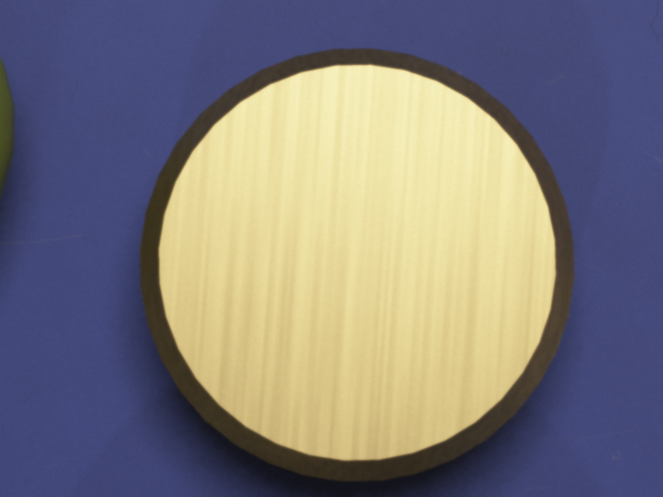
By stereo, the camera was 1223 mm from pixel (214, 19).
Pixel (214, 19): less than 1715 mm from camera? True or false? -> True
